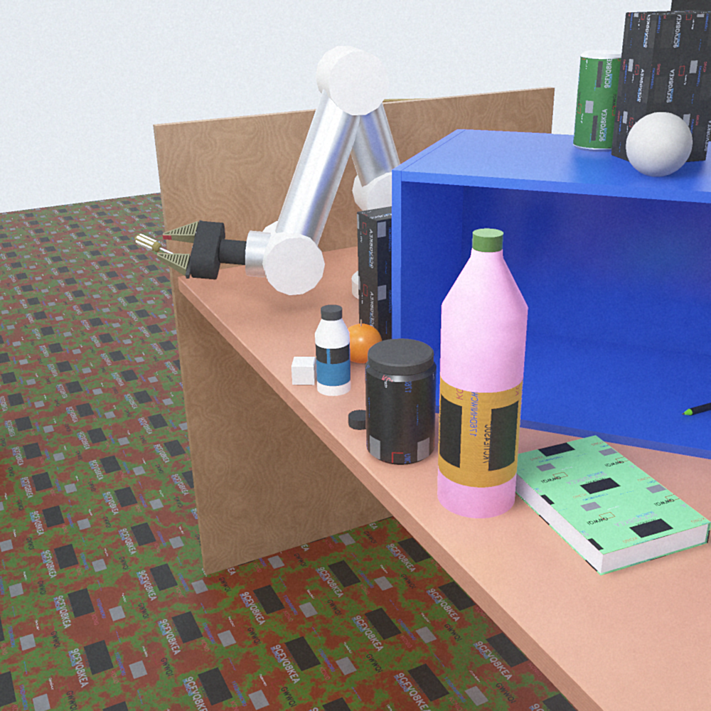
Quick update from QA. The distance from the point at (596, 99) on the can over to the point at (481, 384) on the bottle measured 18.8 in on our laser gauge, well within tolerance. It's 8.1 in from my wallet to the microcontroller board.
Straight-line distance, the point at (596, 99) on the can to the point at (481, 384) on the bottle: 18.8 in.
